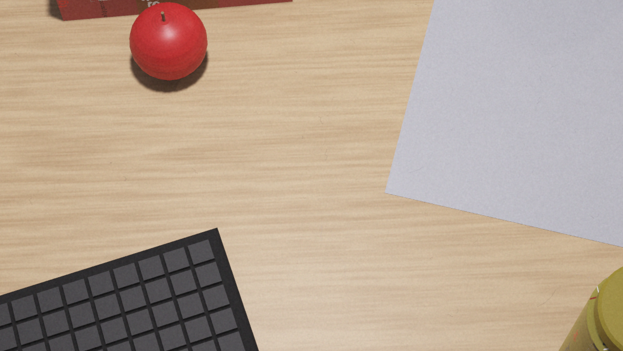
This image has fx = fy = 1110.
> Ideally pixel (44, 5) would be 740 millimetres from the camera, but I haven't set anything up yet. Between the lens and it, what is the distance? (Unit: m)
0.946 meters
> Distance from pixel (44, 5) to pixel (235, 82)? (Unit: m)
0.183 meters
